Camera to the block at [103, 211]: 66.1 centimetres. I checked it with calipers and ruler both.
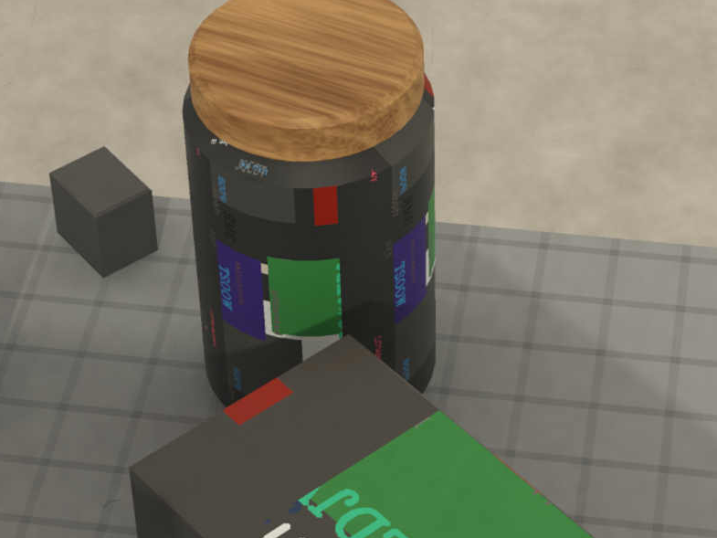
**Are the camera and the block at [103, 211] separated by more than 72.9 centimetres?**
No.

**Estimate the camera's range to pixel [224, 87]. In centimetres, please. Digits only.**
57

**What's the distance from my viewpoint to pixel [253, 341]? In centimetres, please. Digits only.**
60.8

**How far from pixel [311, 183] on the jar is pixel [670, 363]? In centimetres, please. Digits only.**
12.4

